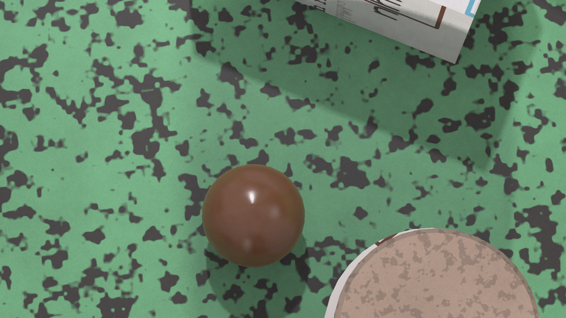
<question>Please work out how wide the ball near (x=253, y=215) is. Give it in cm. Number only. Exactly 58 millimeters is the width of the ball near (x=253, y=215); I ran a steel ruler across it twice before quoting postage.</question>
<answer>5.8</answer>
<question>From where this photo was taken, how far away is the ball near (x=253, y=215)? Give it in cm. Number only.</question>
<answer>92.6</answer>
